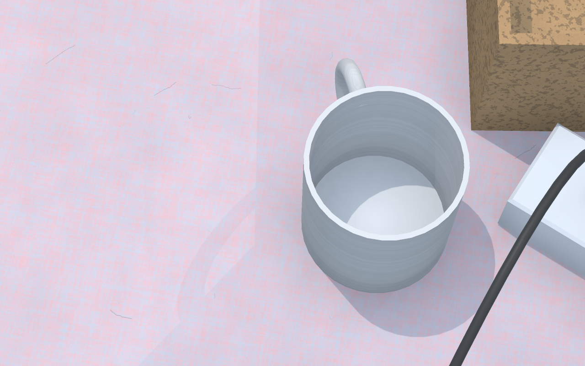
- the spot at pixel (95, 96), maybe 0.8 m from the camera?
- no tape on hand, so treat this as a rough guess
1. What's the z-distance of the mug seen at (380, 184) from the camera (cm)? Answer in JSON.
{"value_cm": 83.9}
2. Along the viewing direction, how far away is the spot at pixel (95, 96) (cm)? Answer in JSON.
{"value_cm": 86.3}
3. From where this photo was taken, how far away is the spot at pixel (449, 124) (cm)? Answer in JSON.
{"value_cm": 75.2}
